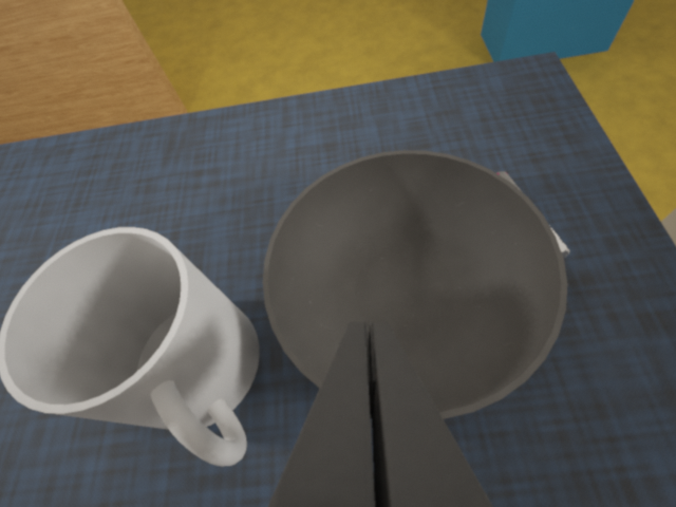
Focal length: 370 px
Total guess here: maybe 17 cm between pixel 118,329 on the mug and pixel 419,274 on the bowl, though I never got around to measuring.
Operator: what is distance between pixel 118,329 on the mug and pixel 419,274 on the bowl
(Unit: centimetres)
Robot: 18.9 cm
